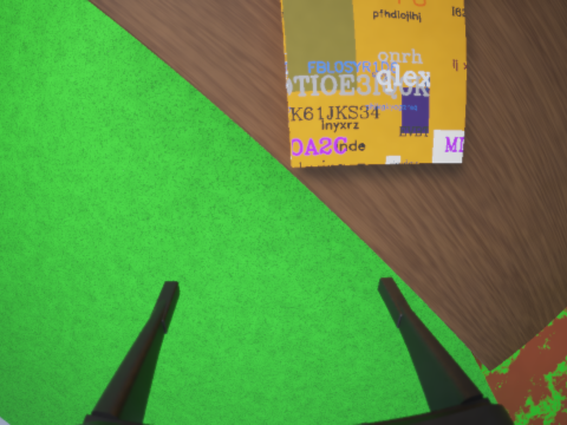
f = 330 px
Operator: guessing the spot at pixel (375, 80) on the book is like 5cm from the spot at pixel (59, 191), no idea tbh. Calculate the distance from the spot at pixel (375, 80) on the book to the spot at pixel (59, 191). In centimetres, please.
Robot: 145.1
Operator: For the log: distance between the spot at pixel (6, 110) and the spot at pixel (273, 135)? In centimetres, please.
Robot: 151.6
